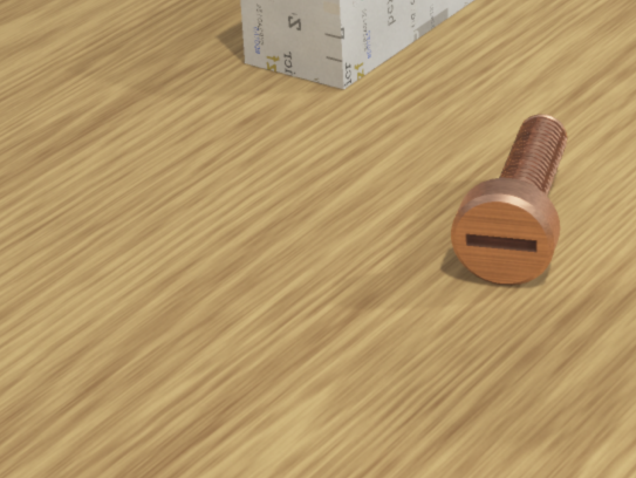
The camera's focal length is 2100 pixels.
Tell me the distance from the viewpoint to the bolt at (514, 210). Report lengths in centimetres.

The bolt at (514, 210) sits 59.5 centimeters from the camera.

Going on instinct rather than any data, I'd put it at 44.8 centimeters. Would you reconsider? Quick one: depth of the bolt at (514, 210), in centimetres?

The camera is separated from the bolt at (514, 210) by 59.5 centimeters.

